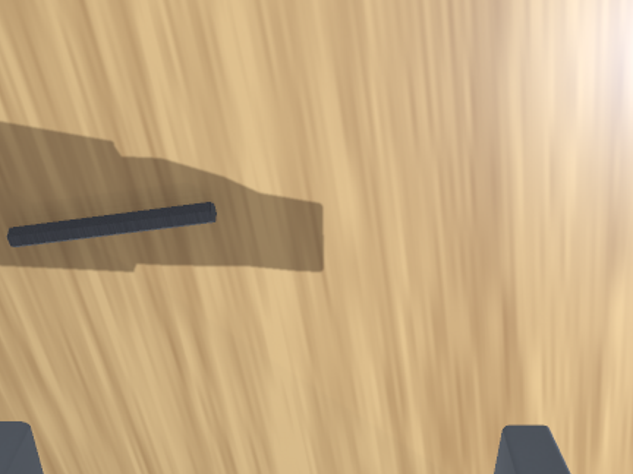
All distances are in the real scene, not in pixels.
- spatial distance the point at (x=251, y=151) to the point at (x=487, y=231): 7.2 cm
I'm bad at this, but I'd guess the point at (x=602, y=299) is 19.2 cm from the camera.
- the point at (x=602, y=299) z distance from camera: 20.5 cm
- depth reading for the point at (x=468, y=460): 23.9 cm
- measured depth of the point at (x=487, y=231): 19.8 cm
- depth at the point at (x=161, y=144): 19.3 cm
